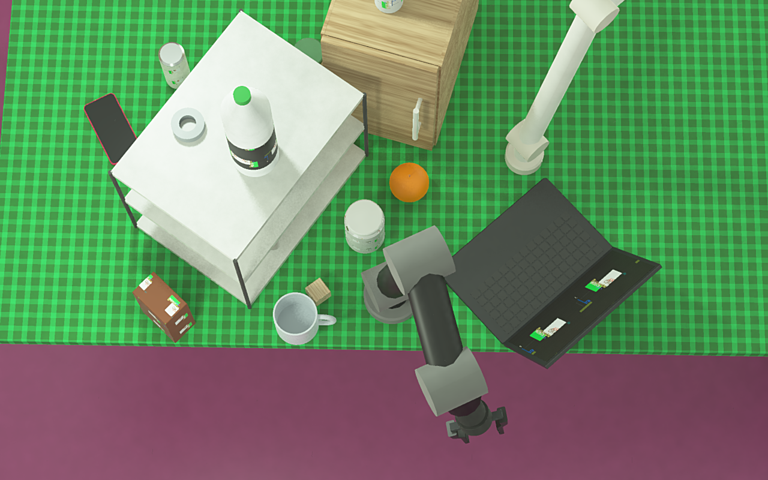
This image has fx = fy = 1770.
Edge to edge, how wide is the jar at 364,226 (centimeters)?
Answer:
8 centimeters
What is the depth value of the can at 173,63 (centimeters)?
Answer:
356 centimeters
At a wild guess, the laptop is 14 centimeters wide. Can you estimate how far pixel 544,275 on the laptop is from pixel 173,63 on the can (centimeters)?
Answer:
86 centimeters
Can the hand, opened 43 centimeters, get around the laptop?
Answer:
yes
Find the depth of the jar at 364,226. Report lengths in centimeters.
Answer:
347 centimeters
